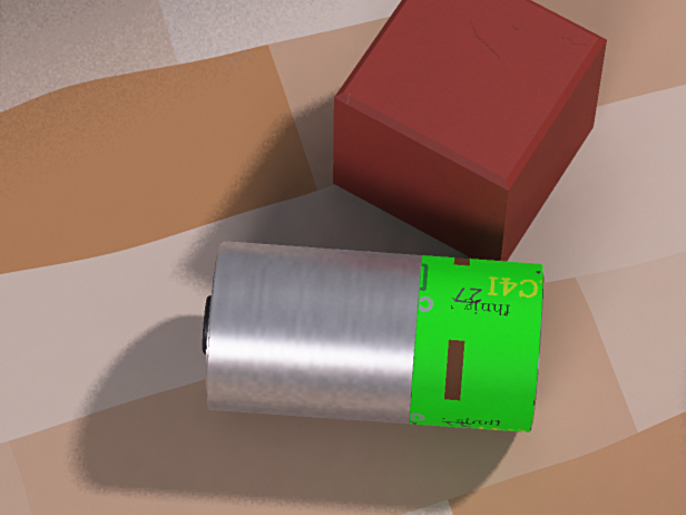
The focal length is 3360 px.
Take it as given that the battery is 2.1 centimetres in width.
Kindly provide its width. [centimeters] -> 2.1 centimetres
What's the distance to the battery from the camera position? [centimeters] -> about 41.2 centimetres
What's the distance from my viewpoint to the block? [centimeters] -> about 42.2 centimetres
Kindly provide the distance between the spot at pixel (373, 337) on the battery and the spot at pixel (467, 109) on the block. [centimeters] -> about 3.2 centimetres
